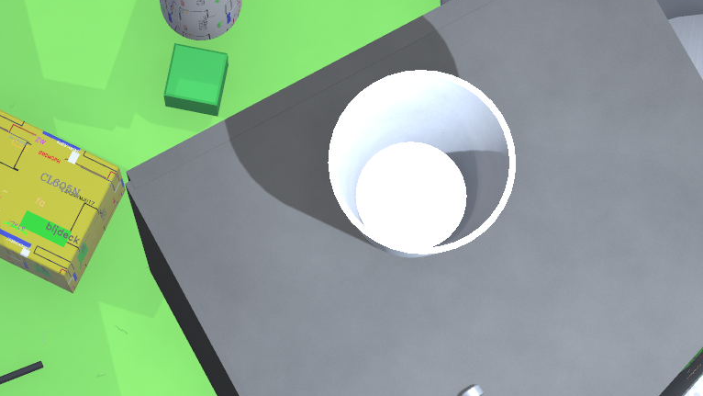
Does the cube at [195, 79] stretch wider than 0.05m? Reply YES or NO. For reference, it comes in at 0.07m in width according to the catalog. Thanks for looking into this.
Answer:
YES
